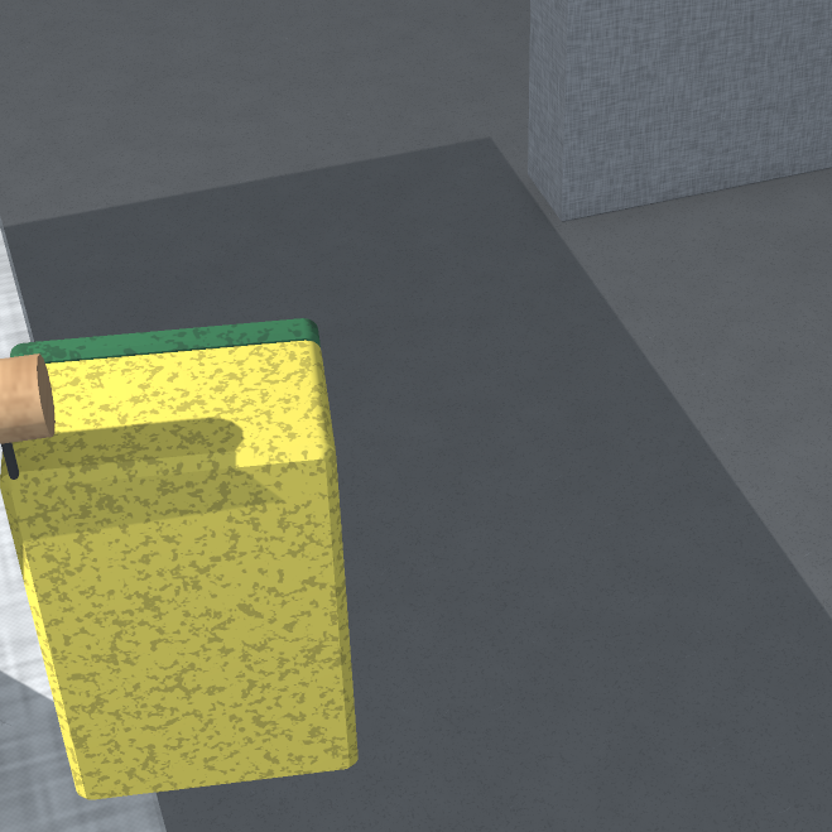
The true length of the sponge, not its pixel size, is 9.3 centimetres.
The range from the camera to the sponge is 29.9 centimetres.
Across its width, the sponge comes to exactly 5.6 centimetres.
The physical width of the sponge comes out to 5.6 centimetres.
